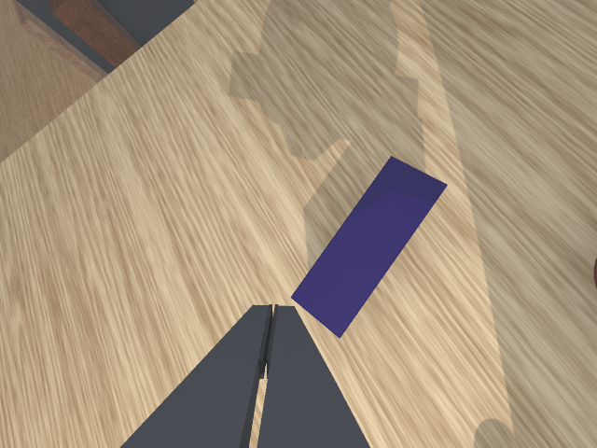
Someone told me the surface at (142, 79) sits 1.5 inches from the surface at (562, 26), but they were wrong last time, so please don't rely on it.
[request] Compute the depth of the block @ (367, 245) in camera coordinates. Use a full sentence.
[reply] Measured from the camera, the block @ (367, 245) is 5.8 inches away.
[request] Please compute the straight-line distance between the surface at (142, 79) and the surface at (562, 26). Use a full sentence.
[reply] The distance from the surface at (142, 79) to the surface at (562, 26) is 15.2 inches.
